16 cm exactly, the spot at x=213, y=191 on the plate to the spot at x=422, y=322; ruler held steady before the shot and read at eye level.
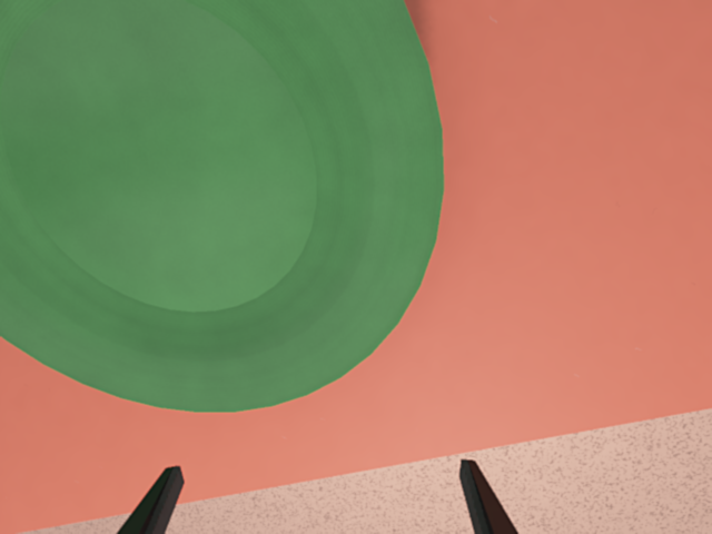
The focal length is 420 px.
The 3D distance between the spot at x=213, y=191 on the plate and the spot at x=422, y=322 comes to 16 cm.
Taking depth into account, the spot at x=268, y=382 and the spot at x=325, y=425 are 7.9 cm apart.
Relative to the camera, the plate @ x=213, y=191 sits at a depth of 25.8 cm.
